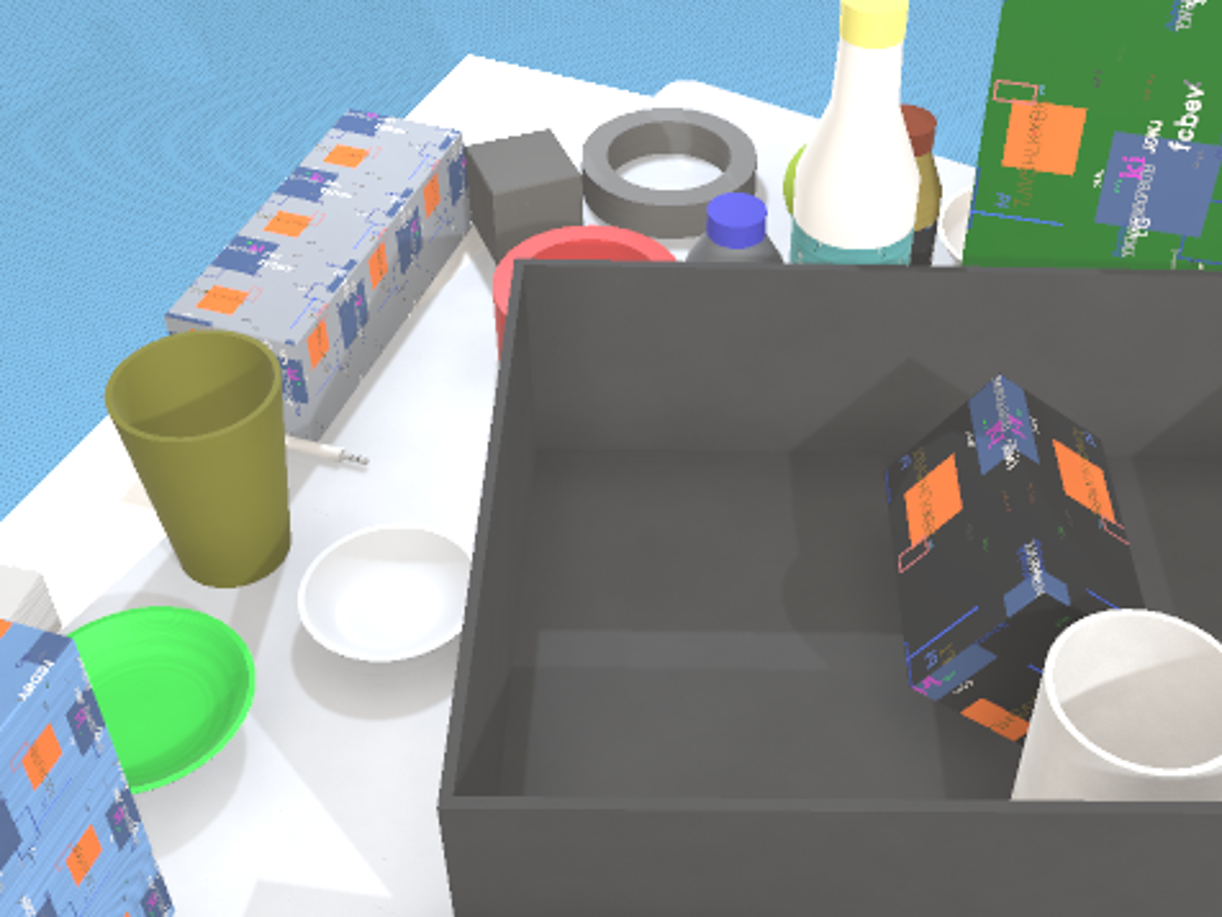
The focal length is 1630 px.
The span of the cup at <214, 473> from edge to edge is 6.6 centimeters.
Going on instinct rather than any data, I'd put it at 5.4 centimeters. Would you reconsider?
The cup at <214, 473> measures 6.6 centimeters across.
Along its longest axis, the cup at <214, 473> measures 11.7 centimeters.
